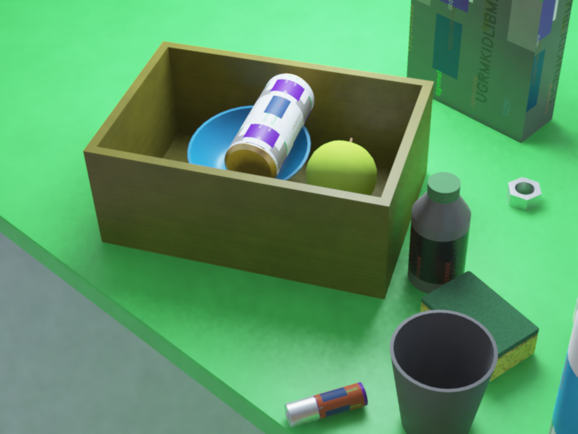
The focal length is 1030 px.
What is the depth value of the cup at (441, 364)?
88.8 cm
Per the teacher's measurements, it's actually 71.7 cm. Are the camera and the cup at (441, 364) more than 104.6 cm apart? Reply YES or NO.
NO
